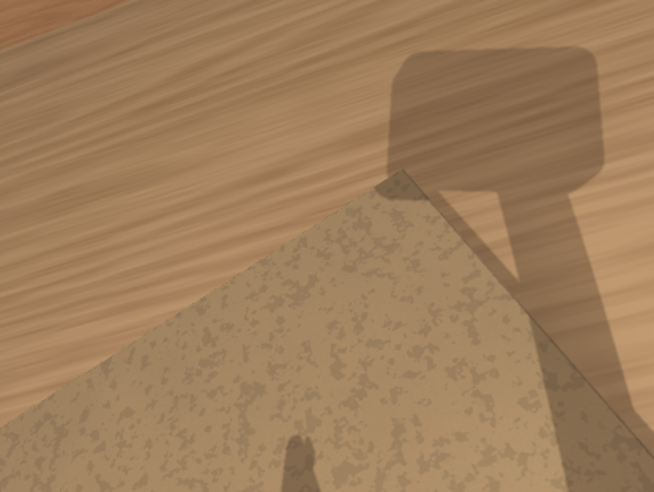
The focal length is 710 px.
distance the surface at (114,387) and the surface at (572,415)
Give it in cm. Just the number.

13.2

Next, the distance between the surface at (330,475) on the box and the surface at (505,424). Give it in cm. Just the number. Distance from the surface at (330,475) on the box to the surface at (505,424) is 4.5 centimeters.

4.5

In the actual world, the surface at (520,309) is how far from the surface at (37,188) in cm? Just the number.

26.8

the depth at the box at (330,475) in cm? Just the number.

17.6

